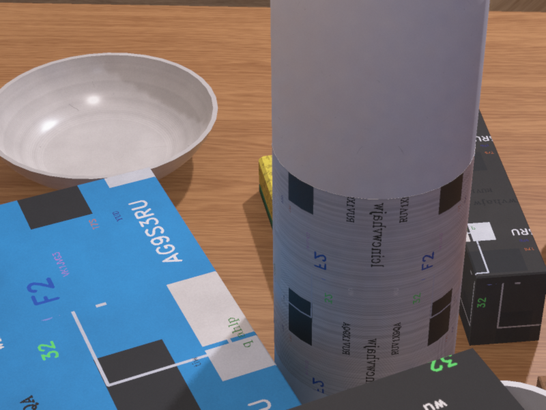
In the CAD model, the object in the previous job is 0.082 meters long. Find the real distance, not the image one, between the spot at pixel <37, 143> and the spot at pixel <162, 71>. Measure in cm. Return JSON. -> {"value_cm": 9.6}
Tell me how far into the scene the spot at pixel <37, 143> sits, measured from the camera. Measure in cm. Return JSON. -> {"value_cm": 83}
